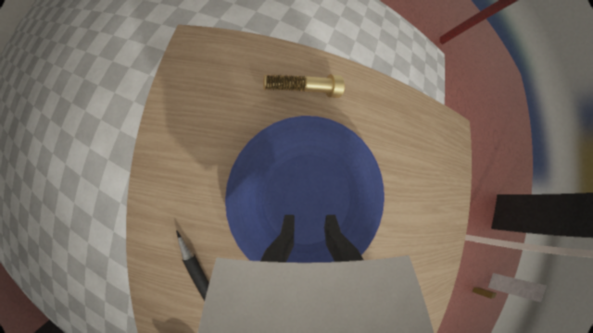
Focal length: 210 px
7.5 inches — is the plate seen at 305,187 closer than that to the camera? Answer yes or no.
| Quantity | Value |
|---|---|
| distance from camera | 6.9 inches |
yes
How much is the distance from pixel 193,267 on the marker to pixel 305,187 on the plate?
4.5 inches
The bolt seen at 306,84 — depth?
6.6 inches
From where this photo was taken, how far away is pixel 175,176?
5.9 inches
